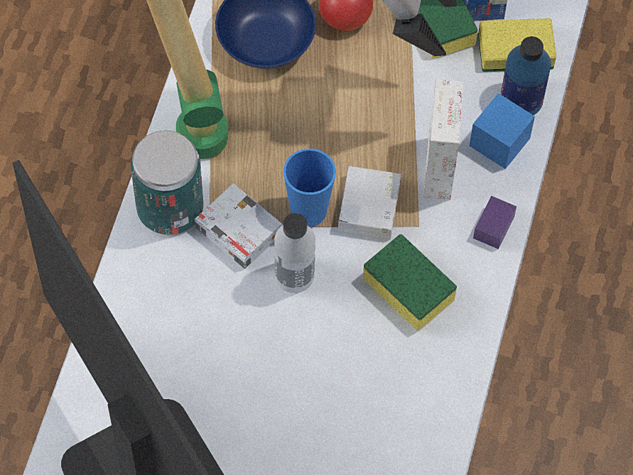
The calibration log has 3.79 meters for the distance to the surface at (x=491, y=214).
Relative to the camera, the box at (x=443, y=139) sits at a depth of 3.66 meters.
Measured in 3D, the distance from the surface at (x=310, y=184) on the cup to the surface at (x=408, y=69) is 0.34 meters.
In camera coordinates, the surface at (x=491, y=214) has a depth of 3.79 meters.
